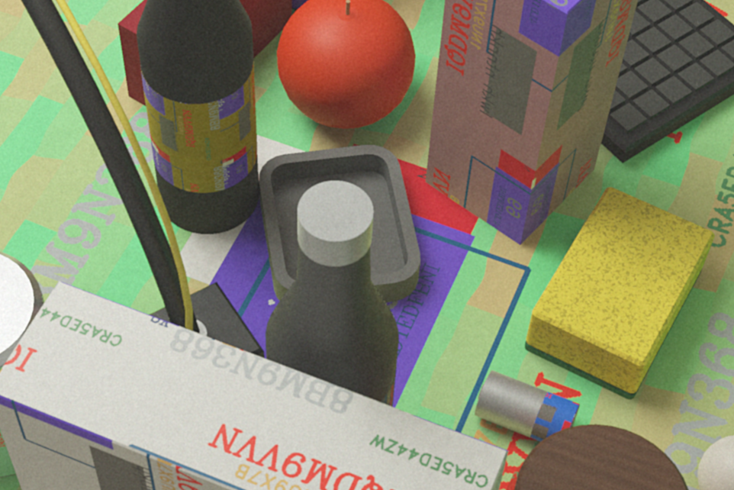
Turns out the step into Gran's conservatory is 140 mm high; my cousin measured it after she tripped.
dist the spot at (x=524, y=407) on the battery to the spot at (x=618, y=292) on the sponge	84 mm
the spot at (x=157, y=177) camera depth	837 mm
